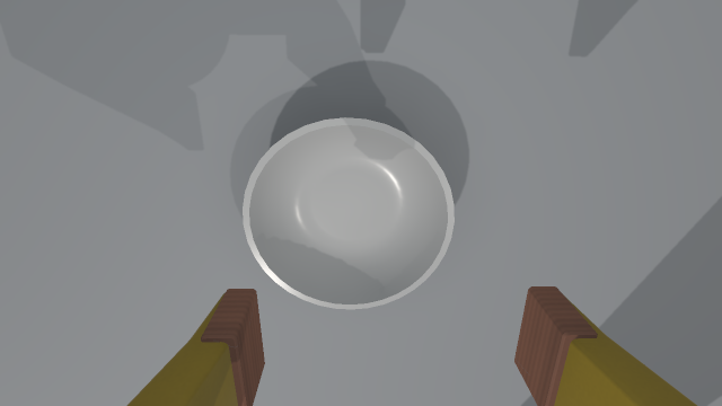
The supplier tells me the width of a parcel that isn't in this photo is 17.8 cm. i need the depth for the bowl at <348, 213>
Approximately 19 cm.

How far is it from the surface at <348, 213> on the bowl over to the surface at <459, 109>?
Approximately 7.3 cm.

